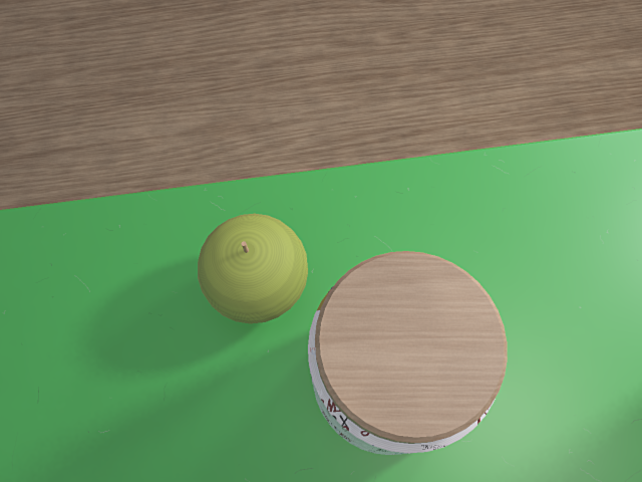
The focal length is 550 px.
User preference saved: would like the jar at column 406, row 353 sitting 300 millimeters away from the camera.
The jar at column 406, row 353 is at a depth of 225 millimeters.
